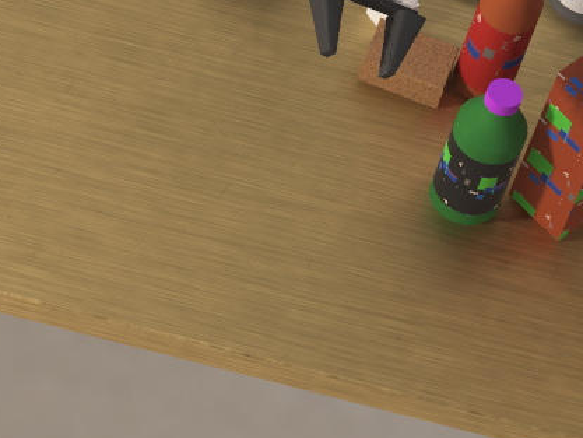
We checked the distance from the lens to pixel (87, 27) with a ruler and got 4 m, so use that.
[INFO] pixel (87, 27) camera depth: 4 m
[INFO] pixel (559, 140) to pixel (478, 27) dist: 0.14 m
